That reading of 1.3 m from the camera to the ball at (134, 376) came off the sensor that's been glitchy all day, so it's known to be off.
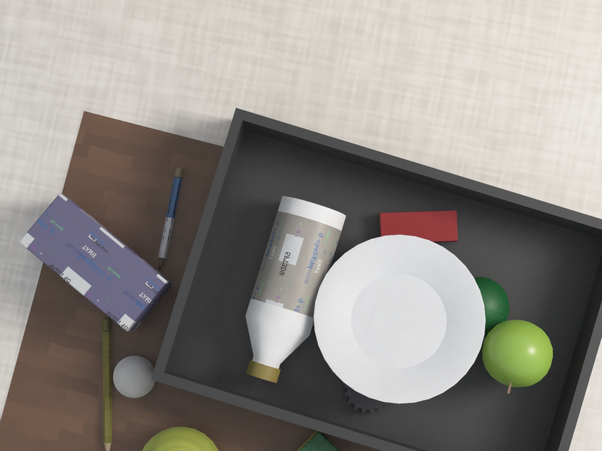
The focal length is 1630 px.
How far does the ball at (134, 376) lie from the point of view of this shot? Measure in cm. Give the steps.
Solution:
Actual size ≈ 3.6 cm
Opposite edges: (113, 378), (151, 375)
Apparent size = √((151 - 113)² + (378 - 375)²) = 38 px
Depth = focal length × actual size / apparent size = 1630 × 3.6 / 38 = 154.4 cm
